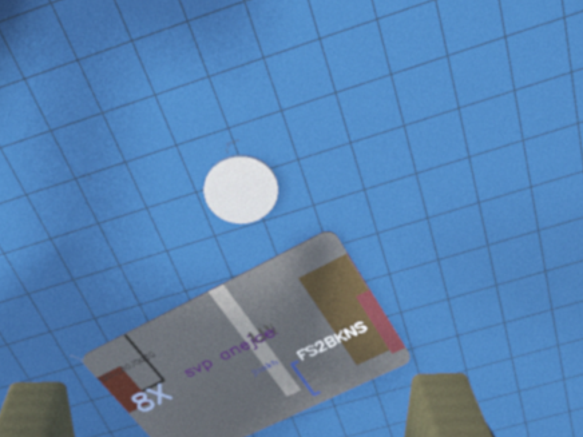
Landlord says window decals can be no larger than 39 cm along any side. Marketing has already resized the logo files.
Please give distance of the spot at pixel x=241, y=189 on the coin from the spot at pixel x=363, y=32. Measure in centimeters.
roughly 5 centimeters
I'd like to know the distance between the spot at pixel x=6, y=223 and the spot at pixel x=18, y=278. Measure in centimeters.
1.8 centimeters
